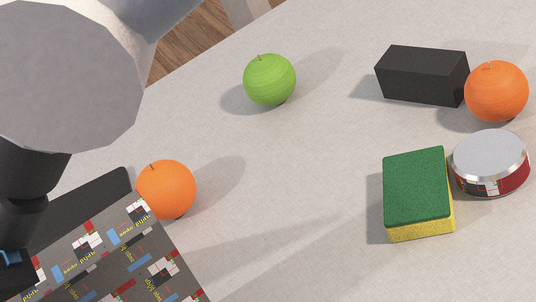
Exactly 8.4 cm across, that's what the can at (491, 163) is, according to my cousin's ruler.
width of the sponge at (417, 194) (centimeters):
7.7
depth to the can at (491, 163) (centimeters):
94.6
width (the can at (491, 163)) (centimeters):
8.4
